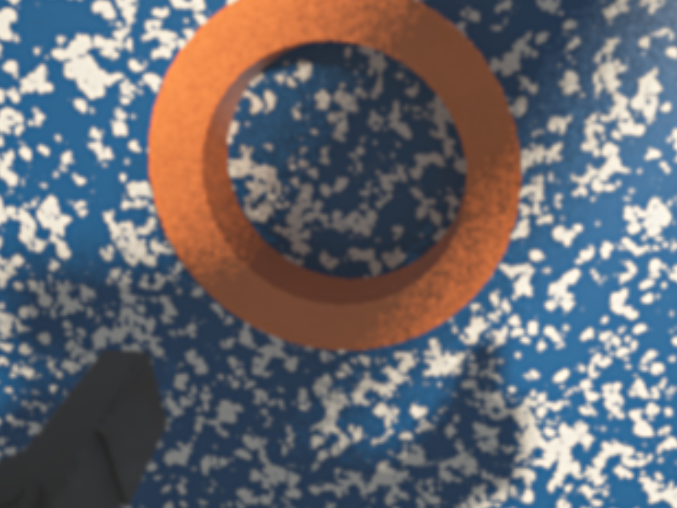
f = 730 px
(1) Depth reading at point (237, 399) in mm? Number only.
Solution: 268
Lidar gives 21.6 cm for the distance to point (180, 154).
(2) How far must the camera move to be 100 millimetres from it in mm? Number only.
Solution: 116
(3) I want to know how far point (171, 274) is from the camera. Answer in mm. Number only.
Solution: 254
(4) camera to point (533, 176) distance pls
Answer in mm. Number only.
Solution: 224
